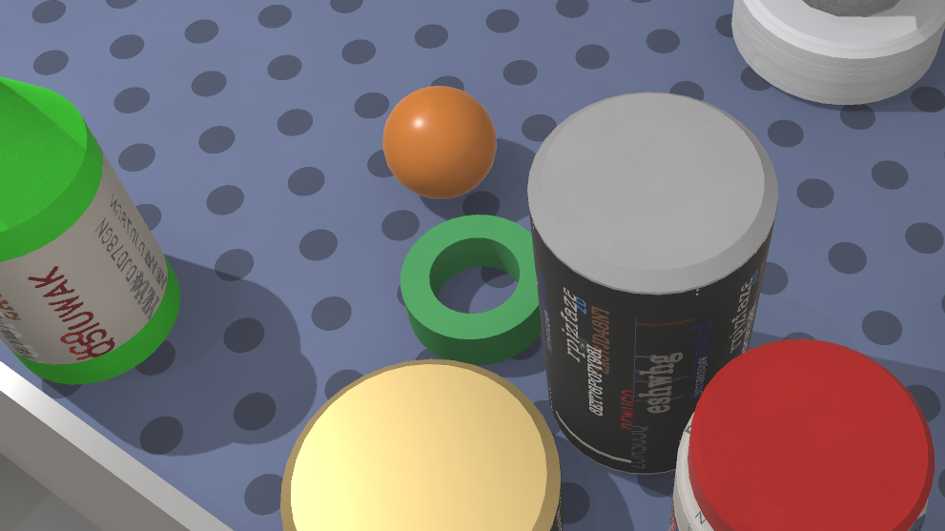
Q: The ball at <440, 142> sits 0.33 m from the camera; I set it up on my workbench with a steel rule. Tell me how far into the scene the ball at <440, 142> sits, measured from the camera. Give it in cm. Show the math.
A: Distance = 33.0 cm (your figure)
No estimate is needed, so the answer is 33.0 cm.
